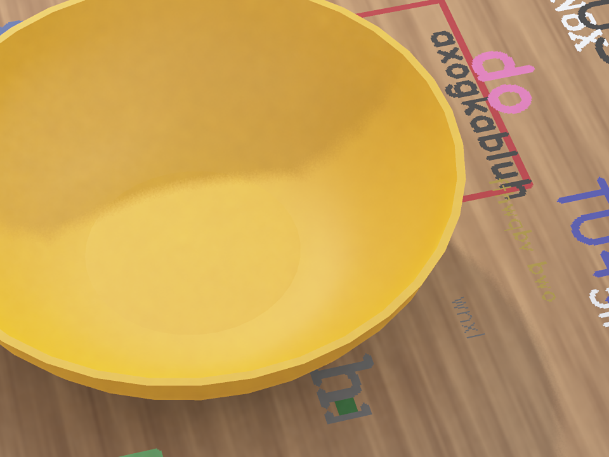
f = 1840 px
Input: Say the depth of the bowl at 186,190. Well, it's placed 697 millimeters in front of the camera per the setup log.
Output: 697 millimeters.
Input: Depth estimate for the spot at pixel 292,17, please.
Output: 703 millimeters.
